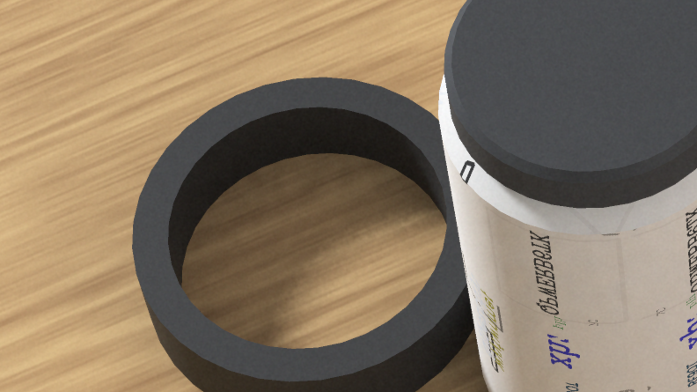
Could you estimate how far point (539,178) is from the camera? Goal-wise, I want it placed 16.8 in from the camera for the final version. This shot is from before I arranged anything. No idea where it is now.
roughly 32 in

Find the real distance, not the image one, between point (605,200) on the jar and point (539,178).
roughly 0.7 in

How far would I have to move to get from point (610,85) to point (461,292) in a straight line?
roughly 5.2 in

